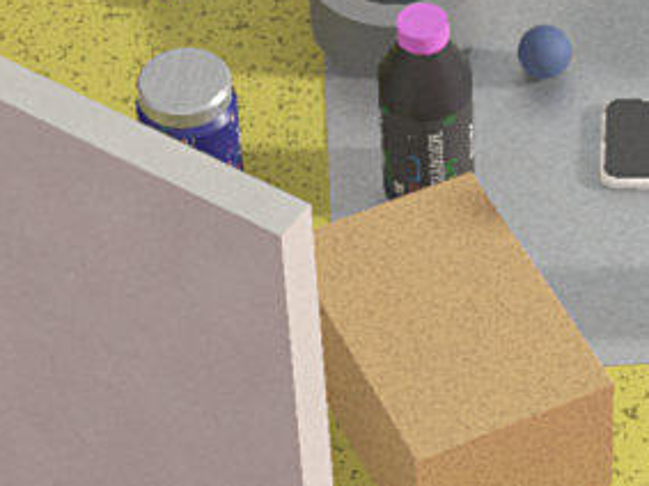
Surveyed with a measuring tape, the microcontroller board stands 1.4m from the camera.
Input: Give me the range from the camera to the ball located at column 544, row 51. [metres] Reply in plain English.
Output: The z-distance from the camera to the ball located at column 544, row 51 is 2.14m.
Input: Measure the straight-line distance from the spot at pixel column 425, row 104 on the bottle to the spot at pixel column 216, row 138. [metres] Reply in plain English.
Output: Taking depth into account, the spot at pixel column 425, row 104 on the bottle and the spot at pixel column 216, row 138 are 0.13m apart.
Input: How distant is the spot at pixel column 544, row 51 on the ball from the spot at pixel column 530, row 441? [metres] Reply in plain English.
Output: Taking depth into account, the spot at pixel column 544, row 51 on the ball and the spot at pixel column 530, row 441 are 0.35m apart.
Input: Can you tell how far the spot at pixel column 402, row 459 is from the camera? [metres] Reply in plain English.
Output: The spot at pixel column 402, row 459 sits 1.87m from the camera.
